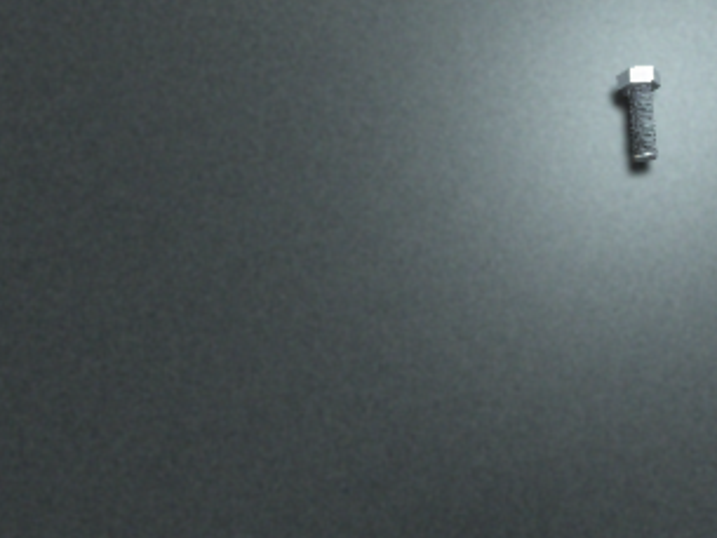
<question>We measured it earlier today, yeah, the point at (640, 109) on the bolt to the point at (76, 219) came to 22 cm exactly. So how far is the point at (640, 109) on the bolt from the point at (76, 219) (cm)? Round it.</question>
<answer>22 cm</answer>
